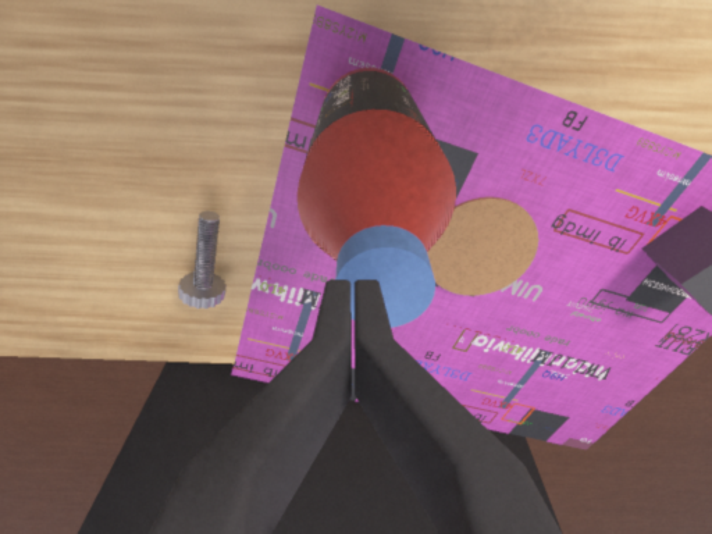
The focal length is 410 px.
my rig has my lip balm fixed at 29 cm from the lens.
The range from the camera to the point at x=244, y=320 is 40 cm.
